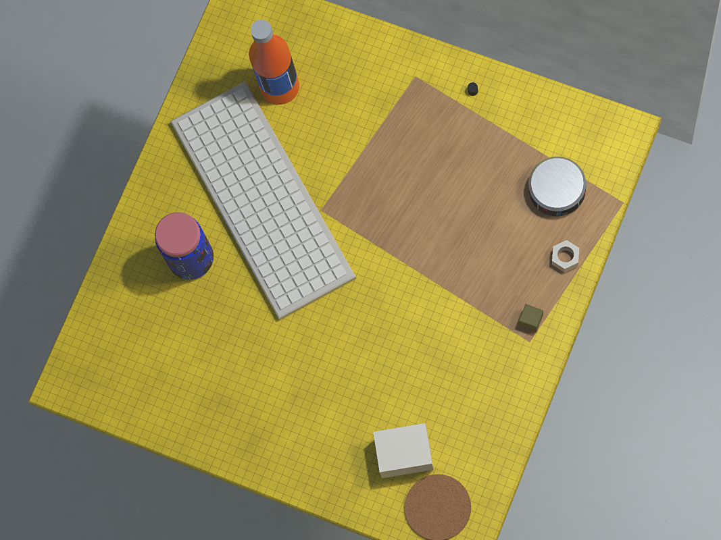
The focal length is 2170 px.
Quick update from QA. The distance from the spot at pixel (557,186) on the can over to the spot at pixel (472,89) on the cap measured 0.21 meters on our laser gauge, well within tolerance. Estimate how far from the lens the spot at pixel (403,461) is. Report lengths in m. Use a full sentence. Along the camera's viewing axis, the spot at pixel (403,461) is 3.17 meters out.
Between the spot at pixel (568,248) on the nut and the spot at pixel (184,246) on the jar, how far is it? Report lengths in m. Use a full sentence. A string stretched from the spot at pixel (184,246) on the jar to the spot at pixel (568,248) on the nut would measure 0.58 meters.
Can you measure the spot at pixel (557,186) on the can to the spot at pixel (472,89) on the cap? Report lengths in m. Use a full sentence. Measured point to point, the spot at pixel (557,186) on the can and the spot at pixel (472,89) on the cap are 0.21 meters apart.
